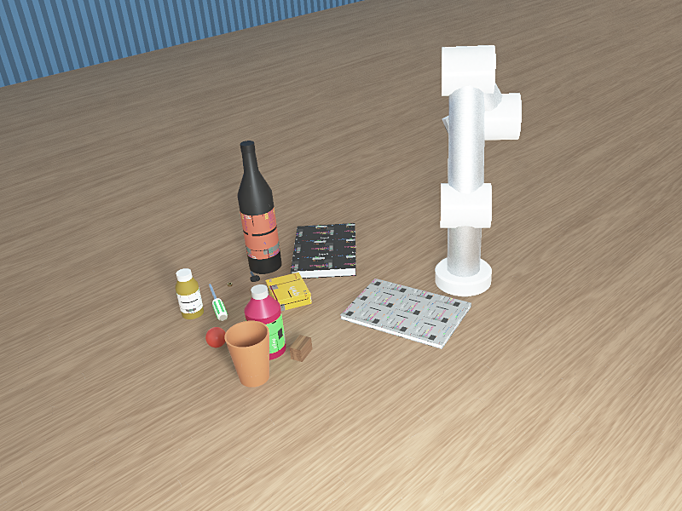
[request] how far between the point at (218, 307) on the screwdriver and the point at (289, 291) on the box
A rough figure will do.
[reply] 15 centimetres
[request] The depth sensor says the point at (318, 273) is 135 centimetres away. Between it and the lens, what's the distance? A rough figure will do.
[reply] 135 centimetres
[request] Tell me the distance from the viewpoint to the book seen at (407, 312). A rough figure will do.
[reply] 121 centimetres
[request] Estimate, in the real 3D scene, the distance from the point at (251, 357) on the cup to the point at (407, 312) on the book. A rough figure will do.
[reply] 32 centimetres
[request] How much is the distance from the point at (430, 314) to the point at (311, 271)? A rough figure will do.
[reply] 28 centimetres
